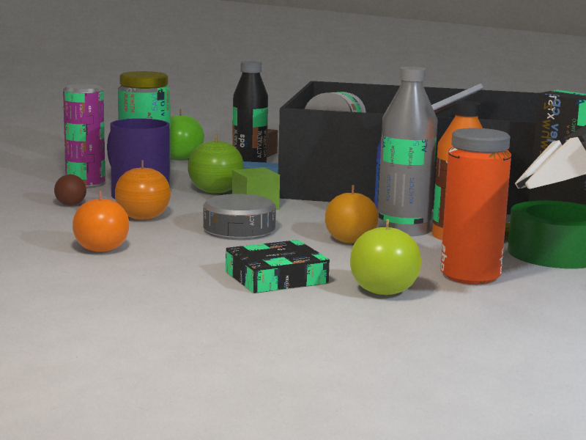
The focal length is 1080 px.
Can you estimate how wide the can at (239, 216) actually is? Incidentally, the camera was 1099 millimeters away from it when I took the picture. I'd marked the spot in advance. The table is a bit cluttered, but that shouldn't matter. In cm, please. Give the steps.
Distance from the camera ~ 109.9 cm (as stated)
Edges: (204, 217), (275, 217)
Span in pixels = 275 - 204 = 71 px
Real span = distance from the camera * span in pixels / focal length = 109.9 * 71 / 1080 = 7.2 cm
